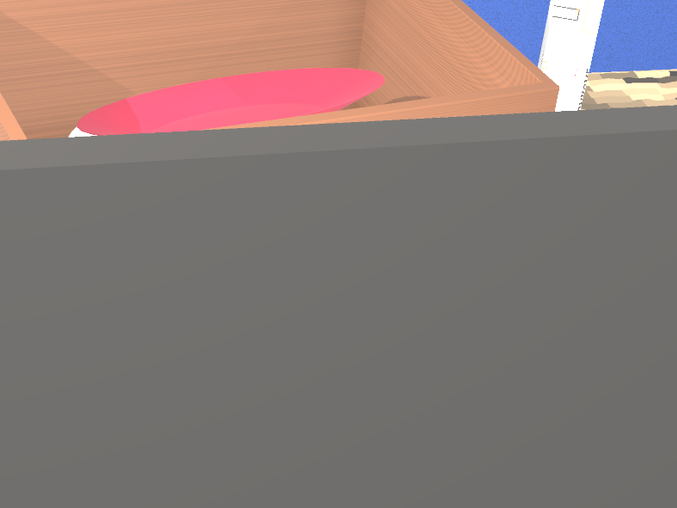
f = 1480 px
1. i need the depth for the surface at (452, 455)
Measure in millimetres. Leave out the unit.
680
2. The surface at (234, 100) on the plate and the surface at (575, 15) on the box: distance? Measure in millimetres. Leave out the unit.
305
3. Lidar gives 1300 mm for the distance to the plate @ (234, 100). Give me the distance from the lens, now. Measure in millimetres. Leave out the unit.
1300
